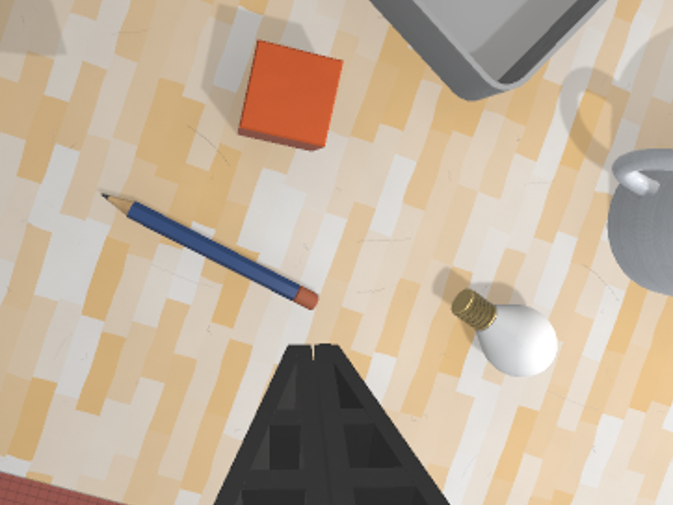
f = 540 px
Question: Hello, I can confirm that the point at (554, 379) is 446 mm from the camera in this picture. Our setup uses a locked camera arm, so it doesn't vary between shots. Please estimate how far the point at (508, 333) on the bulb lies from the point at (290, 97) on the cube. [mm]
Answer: about 215 mm

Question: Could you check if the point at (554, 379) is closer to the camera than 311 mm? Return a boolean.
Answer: false

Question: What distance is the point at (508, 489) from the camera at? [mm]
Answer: about 450 mm

